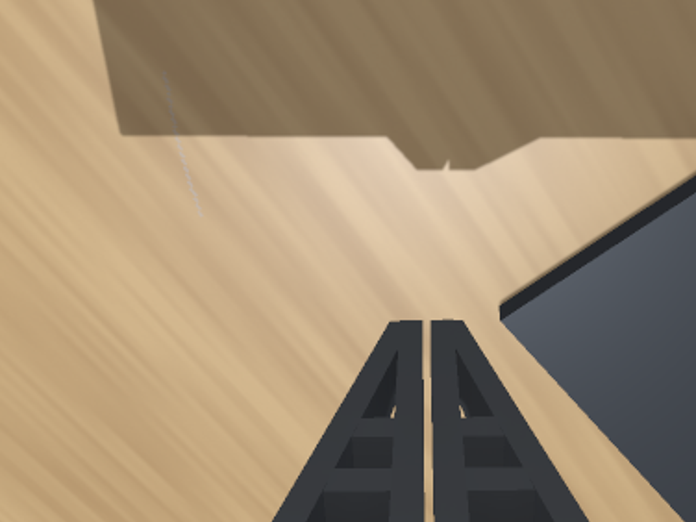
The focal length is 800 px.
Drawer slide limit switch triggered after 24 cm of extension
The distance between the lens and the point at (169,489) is 20 cm.
